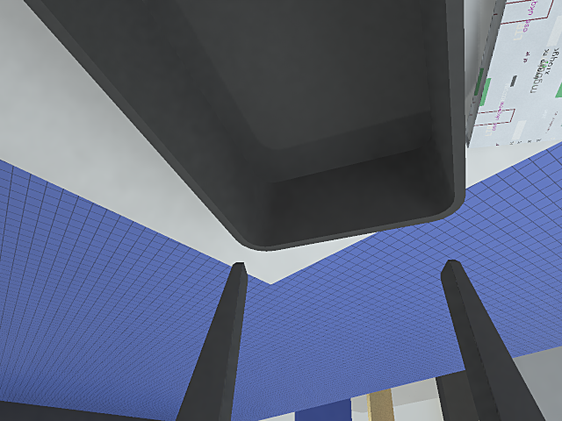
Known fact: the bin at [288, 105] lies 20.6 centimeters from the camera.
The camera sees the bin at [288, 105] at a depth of 20.6 centimeters.
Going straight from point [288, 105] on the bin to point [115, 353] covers 57.7 centimeters.
